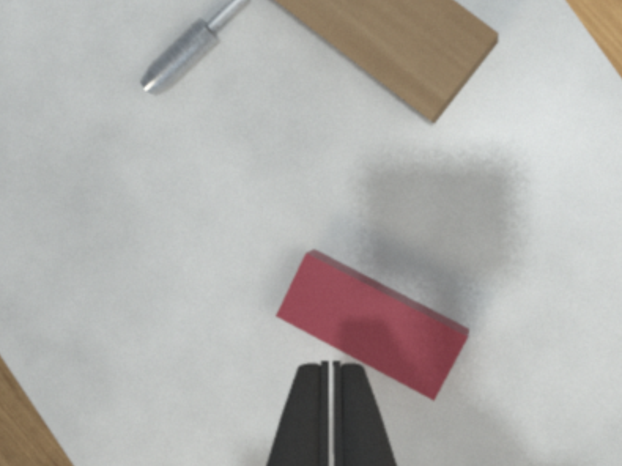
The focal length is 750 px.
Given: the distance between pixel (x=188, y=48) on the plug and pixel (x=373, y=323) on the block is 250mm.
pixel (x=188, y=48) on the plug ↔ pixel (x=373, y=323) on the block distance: 250mm
